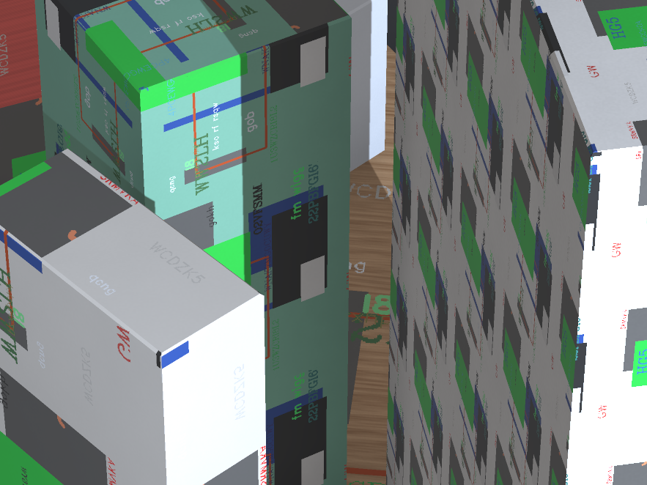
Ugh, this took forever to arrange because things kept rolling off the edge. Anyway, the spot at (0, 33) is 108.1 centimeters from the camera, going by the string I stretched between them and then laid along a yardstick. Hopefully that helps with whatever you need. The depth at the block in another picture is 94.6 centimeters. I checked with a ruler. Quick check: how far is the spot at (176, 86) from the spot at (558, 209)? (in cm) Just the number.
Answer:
19.1
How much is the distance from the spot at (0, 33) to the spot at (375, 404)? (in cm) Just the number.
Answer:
18.3
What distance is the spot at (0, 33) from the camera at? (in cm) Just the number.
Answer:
108.1
